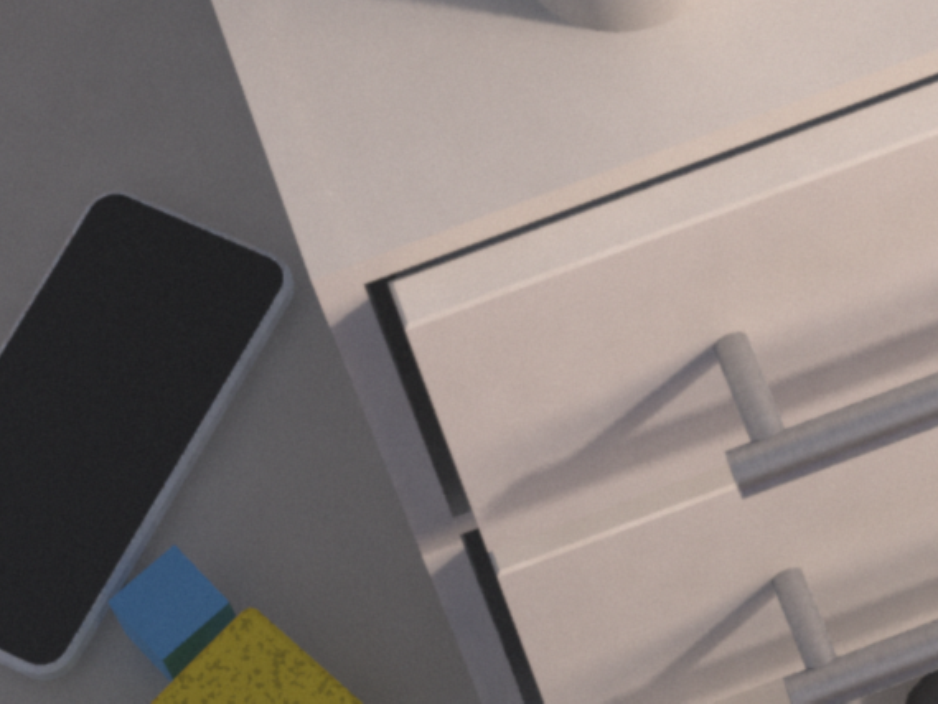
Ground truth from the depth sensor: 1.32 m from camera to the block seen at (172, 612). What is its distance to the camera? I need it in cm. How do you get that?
Depth = 132.0 cm (as stated)
Answer: 132.0 cm
